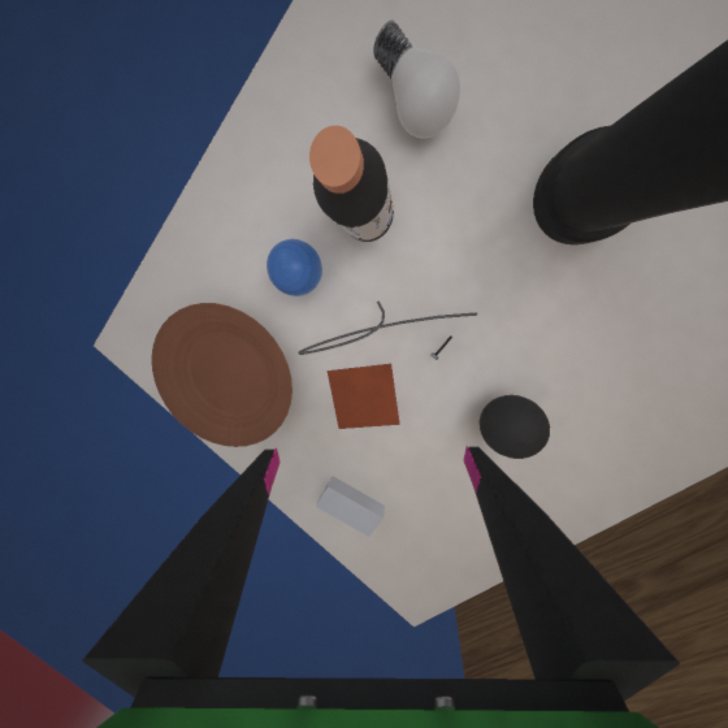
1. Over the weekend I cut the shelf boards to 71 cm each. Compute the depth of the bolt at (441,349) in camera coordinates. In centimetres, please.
Seen from the camera, the bolt at (441,349) lies at a depth of 31.4 cm.
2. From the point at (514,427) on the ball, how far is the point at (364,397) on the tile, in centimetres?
Taking depth into account, the point at (514,427) on the ball and the point at (364,397) on the tile are 16.6 cm apart.
